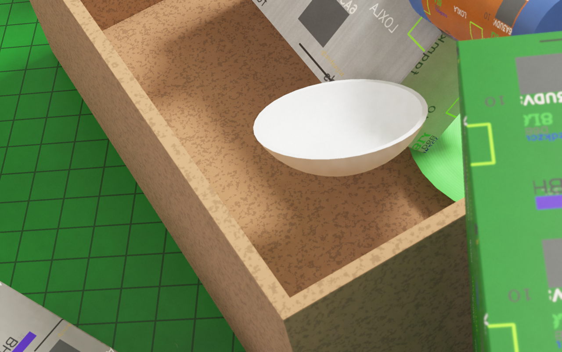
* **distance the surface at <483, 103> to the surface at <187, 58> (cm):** 45.3
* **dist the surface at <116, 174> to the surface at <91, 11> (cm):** 13.7
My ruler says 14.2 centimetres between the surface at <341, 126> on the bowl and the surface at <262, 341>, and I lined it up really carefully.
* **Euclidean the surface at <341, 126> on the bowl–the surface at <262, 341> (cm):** 14.2
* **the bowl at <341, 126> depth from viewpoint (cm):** 64.6
